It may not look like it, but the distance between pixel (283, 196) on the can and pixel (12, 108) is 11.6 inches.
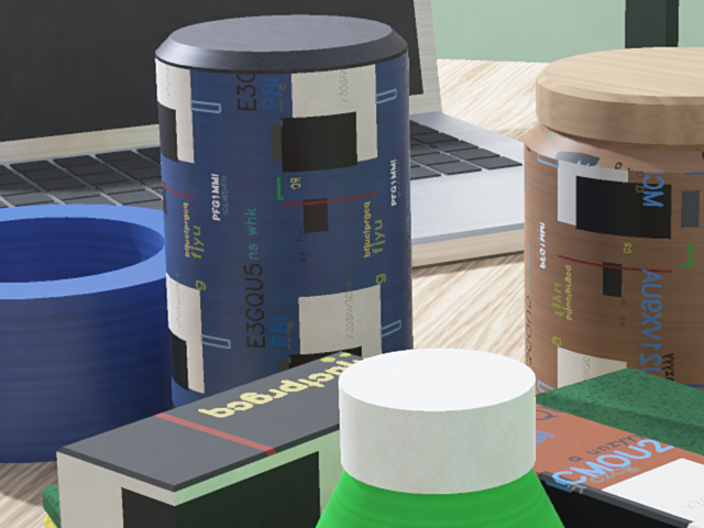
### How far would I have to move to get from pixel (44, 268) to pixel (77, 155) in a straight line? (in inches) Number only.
7.2

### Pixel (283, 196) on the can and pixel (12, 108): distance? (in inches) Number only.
11.6

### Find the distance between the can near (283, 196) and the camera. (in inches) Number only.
15.4

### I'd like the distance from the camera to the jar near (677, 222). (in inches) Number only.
16.8

